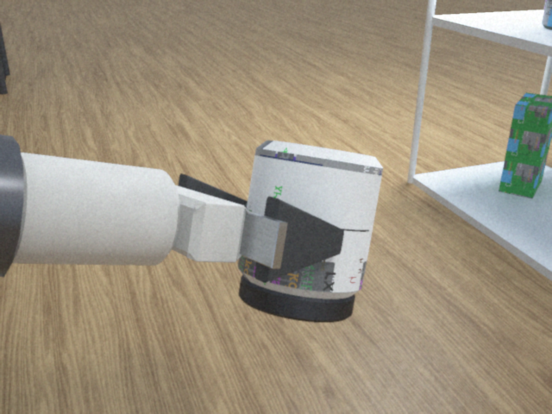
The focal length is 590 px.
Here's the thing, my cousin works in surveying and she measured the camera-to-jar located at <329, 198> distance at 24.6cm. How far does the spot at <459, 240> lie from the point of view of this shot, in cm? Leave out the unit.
65.7

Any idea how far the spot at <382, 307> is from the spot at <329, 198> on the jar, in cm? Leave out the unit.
32

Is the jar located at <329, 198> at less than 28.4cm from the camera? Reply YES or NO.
YES

